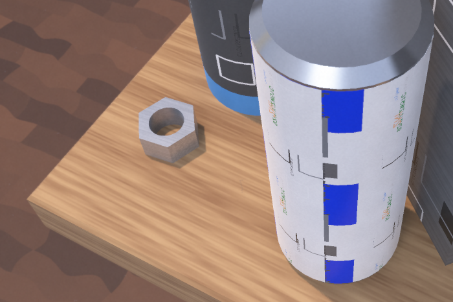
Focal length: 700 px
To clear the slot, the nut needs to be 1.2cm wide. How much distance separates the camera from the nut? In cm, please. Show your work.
Physical span ≈ 2.7 cm
Edge pixels: (139, 132), (197, 128)
Span in the image = √((197 − 139)² + (132 − 128)²) = 58 px
Distance from the camera = focal length × physical span ÷ span in the image = 700 × 2.7 ÷ 58 = 32.6 cm
